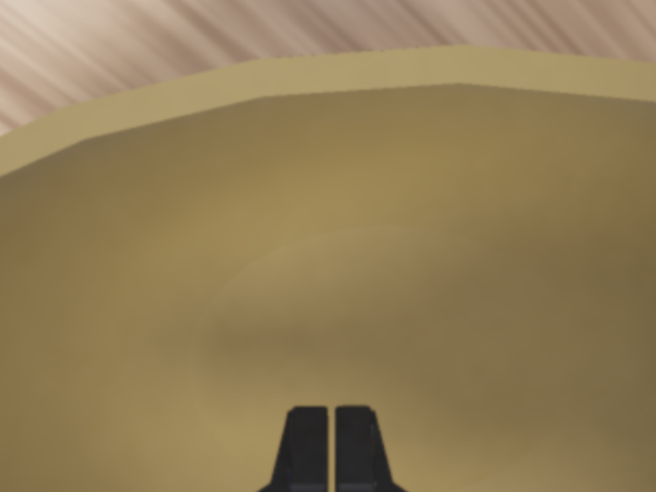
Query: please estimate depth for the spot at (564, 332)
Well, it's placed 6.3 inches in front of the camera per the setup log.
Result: 6.3 inches.
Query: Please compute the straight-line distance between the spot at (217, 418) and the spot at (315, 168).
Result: 2.9 inches.
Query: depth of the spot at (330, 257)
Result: 5.9 inches.
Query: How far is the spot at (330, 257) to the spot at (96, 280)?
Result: 1.7 inches.
